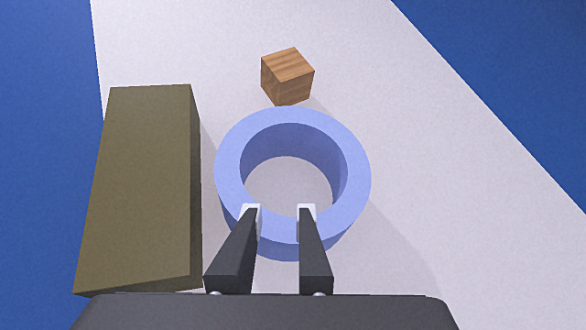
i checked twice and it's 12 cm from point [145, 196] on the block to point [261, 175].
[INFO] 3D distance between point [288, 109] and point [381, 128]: 14.1 cm
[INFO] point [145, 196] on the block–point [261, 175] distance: 12 cm
